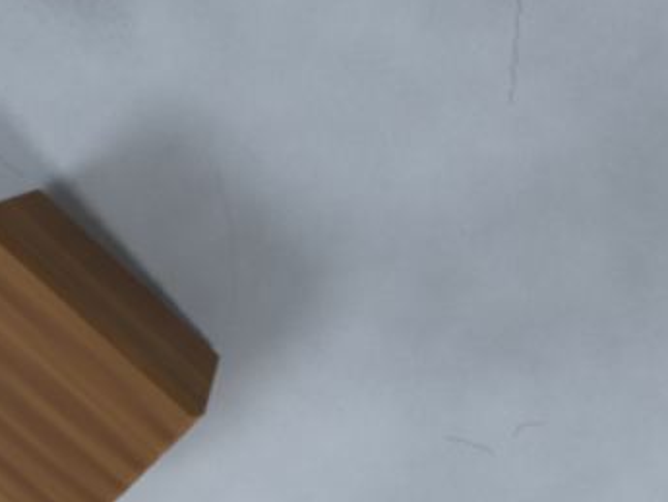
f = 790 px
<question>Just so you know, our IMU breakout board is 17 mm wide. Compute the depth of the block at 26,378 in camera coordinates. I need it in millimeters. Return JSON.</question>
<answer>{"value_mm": 129}</answer>
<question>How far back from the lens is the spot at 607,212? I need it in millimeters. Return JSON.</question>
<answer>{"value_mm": 167}</answer>
